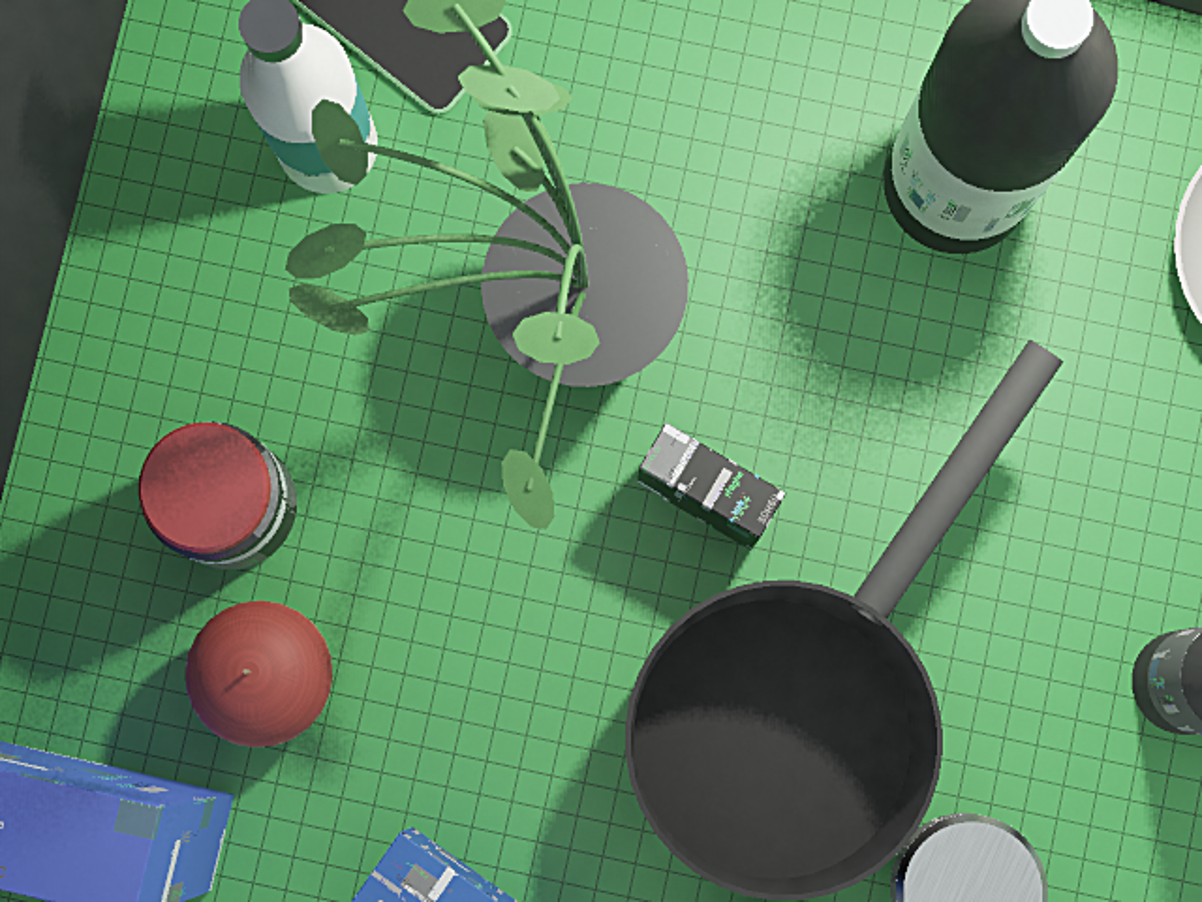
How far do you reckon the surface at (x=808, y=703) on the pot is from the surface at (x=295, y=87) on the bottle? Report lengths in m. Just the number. 0.452
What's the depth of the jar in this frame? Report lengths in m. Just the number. 1.22
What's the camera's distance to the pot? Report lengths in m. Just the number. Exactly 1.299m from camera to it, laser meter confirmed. 1.299
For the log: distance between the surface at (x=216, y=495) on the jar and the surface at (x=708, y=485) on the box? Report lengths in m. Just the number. 0.267
